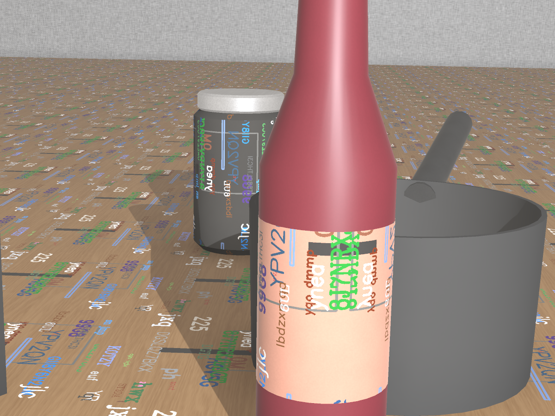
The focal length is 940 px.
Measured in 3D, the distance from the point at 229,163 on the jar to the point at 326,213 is 39.8 centimeters.
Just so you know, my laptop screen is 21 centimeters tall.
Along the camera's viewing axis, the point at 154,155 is 132.7 centimeters out.
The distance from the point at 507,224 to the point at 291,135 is 24.1 centimeters.
